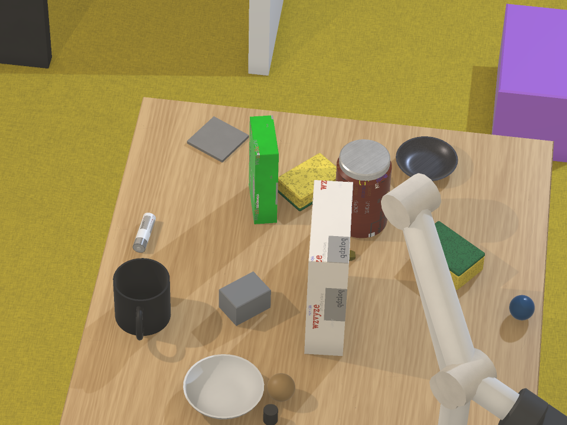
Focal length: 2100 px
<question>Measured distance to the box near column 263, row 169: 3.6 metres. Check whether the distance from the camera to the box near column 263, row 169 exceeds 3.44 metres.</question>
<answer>Yep</answer>
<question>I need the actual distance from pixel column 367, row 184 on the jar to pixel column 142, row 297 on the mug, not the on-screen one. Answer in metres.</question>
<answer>0.43 metres</answer>
